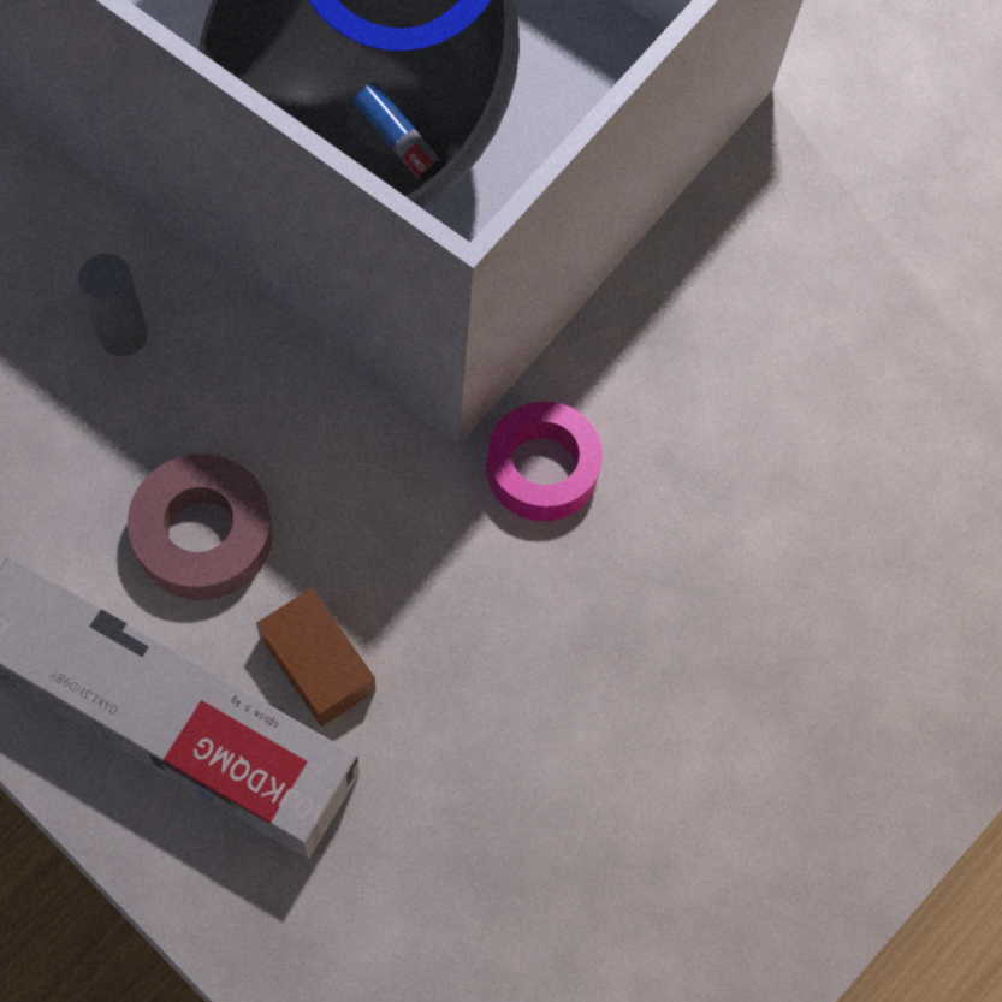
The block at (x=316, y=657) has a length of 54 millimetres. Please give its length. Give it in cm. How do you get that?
True span ≈ 5.4 cm (as stated)
There's nothing to calculate: the length is 5.4 cm.
